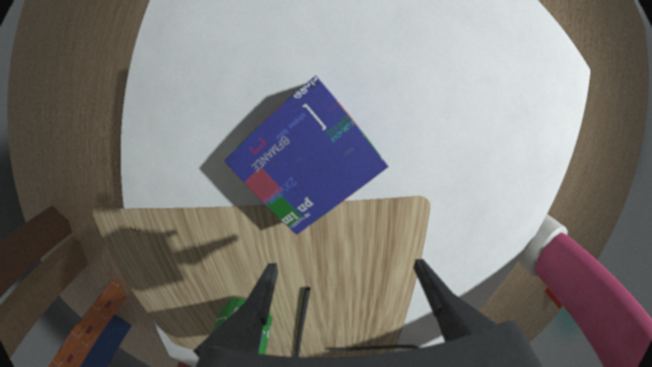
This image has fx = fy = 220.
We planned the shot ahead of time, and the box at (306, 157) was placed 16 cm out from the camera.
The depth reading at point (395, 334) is 30 cm.
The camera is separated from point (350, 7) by 15 cm.
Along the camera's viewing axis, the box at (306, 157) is 16 cm out.
